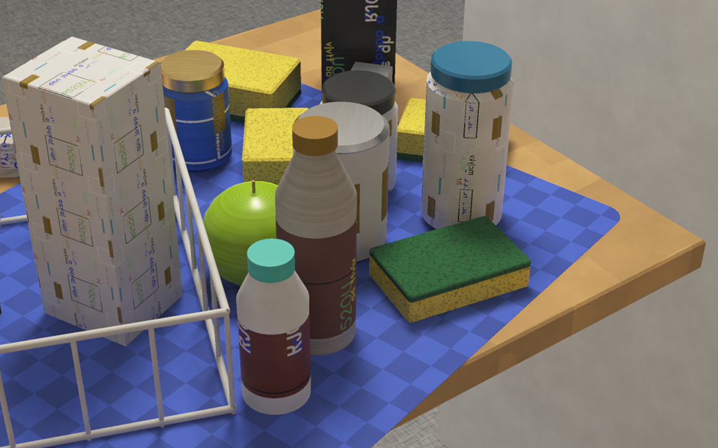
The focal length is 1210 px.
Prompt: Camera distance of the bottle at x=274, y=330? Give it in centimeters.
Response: Depth: 77.5 cm.

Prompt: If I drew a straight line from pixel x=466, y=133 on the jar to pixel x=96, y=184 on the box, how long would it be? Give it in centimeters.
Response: Straight line: 28.9 cm.

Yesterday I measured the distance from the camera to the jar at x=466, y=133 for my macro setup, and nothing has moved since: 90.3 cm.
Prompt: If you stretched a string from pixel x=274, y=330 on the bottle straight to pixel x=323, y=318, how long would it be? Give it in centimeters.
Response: It comes to 7.7 cm.

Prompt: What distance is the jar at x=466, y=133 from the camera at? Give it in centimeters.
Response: 90.3 cm.

